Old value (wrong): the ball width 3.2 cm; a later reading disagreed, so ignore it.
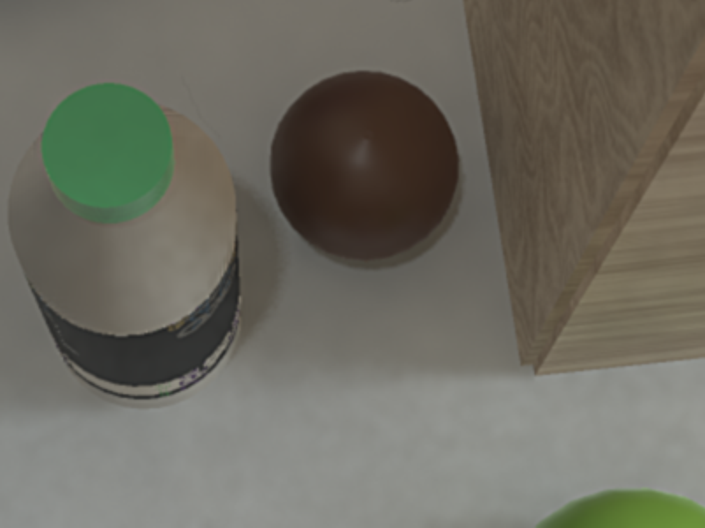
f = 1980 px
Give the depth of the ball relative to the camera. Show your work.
Actual size ~ 5.5 cm
Opposite edges: (269, 165), (457, 165)
Size in the image = 457 - 269 = 188 px
Distance from the camera = focal length * actual size / size in the image = 1980 * 5.5 / 188 = 57.9 cm
